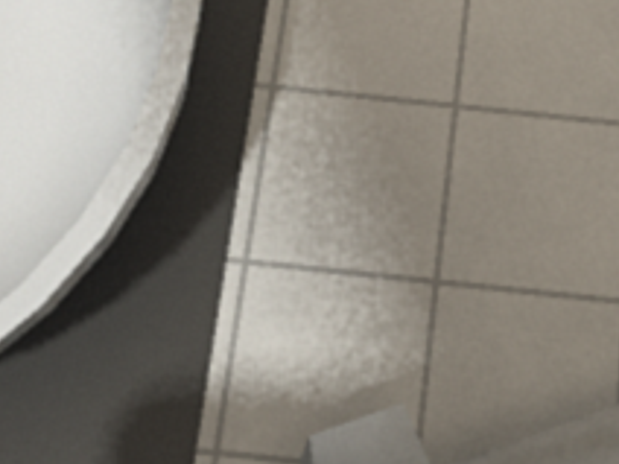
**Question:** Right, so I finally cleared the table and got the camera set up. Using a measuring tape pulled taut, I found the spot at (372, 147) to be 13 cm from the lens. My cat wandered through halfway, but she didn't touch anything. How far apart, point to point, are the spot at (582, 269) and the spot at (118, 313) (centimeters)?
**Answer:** 6

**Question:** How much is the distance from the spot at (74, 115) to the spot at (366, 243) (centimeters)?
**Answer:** 4

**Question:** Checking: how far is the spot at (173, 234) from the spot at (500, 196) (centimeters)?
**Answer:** 4.3

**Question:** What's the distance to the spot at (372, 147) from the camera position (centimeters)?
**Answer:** 13

